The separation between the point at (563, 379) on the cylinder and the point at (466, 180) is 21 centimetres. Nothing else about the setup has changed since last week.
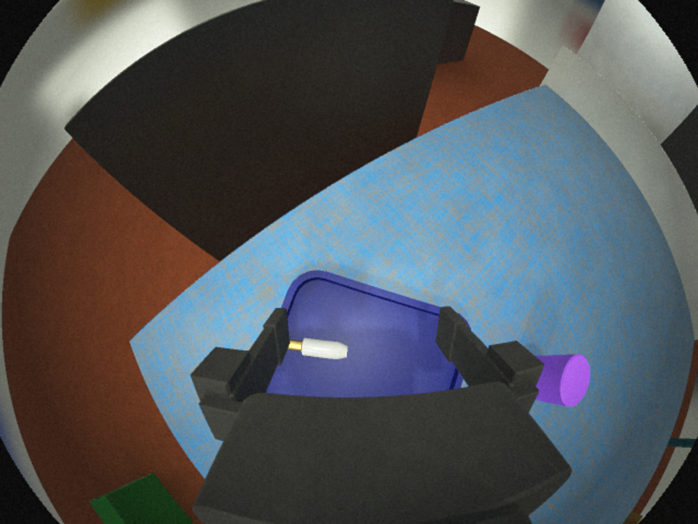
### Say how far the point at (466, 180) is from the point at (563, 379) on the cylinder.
The stated value is 21 centimetres.

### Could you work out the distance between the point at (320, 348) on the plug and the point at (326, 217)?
It comes to 11.3 centimetres.

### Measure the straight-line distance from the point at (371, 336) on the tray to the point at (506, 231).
It comes to 17.3 centimetres.

